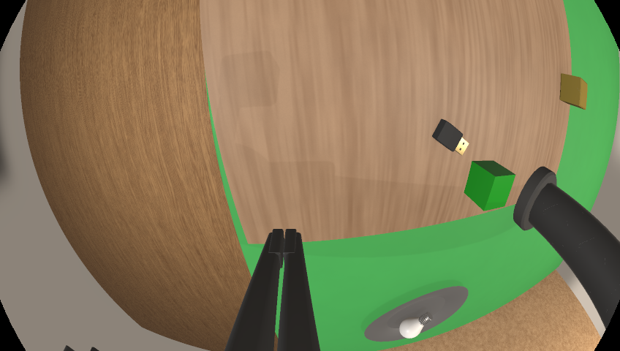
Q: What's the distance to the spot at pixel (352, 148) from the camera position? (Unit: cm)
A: 14.1 centimetres
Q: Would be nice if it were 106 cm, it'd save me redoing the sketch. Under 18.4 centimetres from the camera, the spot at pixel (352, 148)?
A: Yes
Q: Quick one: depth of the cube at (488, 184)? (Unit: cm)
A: 12.3 centimetres
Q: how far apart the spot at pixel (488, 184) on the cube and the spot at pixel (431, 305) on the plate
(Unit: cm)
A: 23.6 centimetres
